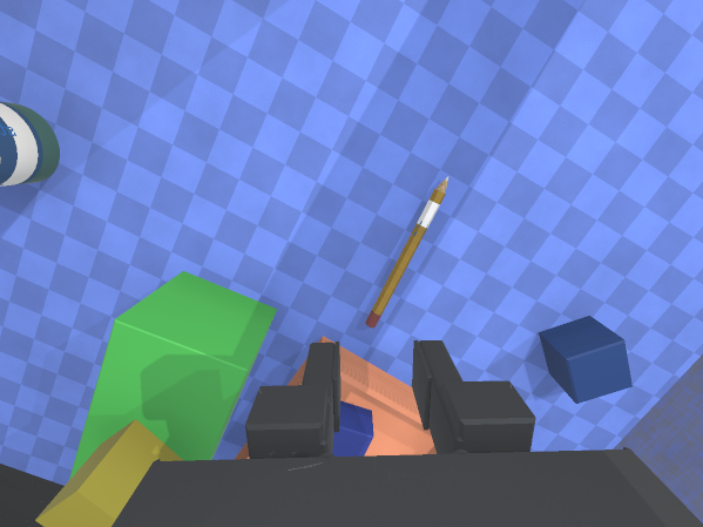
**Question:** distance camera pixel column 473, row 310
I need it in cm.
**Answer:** 29.9 centimeters

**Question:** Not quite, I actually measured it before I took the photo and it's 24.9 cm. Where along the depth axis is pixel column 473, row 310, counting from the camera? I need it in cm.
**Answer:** 24.9 centimeters

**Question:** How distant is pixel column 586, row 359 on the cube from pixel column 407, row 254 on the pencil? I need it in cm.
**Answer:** 12.7 centimeters

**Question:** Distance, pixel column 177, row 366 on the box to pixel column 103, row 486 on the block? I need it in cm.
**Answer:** 5.5 centimeters

